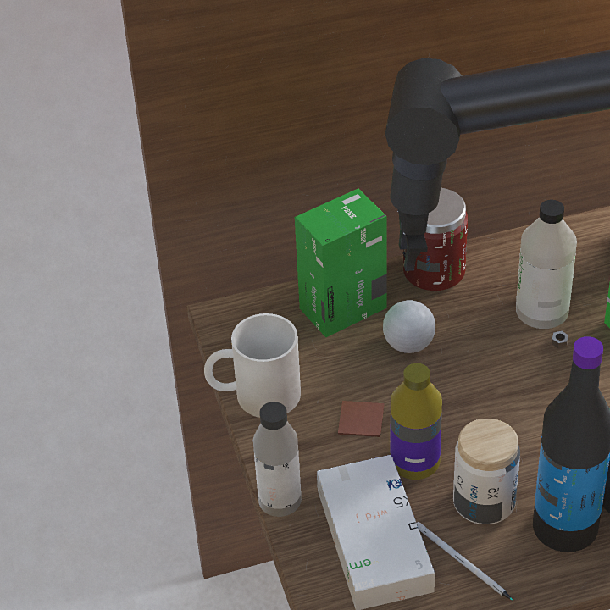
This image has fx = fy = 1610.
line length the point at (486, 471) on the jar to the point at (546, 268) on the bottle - 1.1 ft
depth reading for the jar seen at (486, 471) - 5.9 ft
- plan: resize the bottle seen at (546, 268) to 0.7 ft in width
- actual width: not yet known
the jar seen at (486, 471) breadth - 0.2 ft
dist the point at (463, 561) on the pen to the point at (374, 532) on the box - 0.3 ft
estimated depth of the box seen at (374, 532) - 5.9 ft
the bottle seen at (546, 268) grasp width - 0.2 ft
